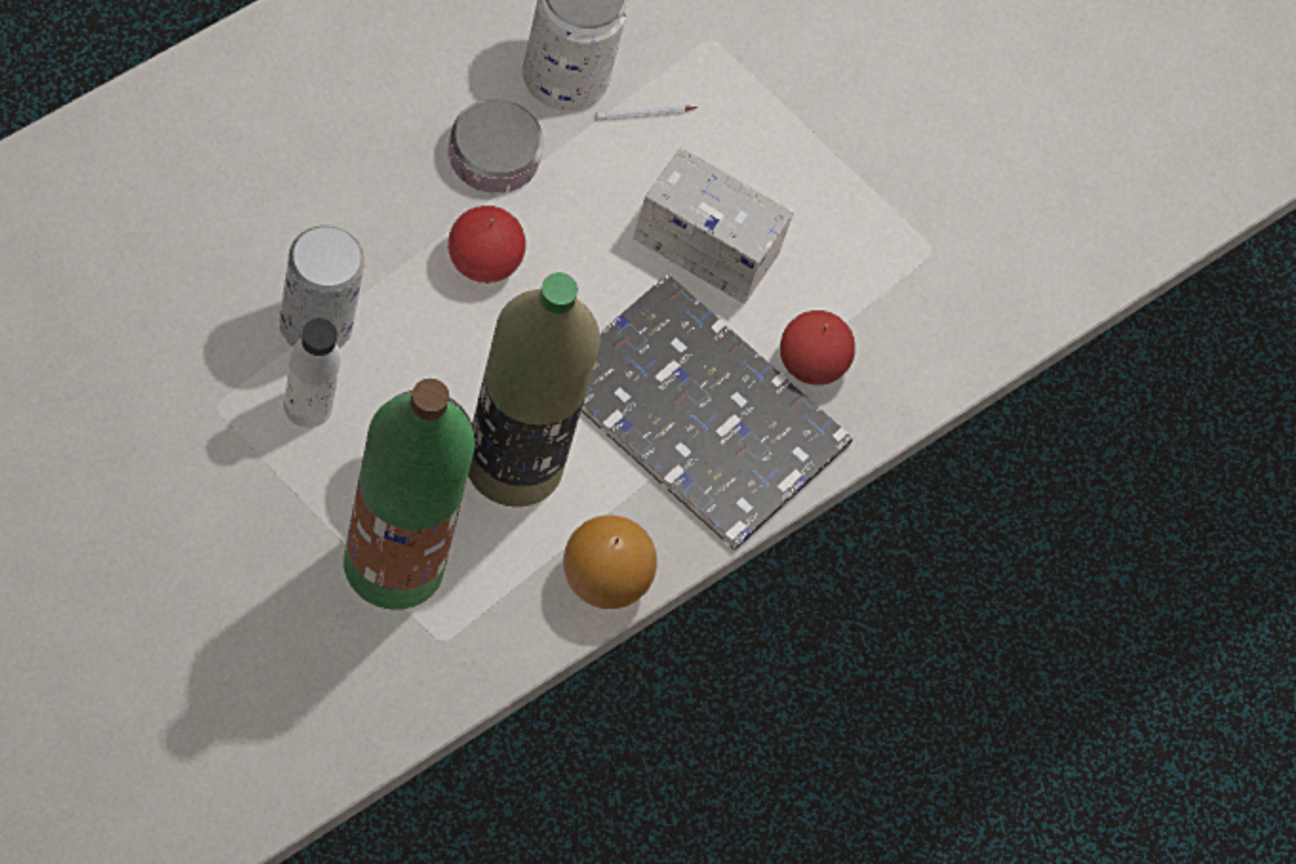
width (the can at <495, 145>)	0.08 m.
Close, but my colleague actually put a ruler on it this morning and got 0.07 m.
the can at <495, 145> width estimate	0.07 m.
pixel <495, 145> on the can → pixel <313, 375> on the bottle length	0.28 m.
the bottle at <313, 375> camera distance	3.07 m.
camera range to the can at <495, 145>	3.25 m.
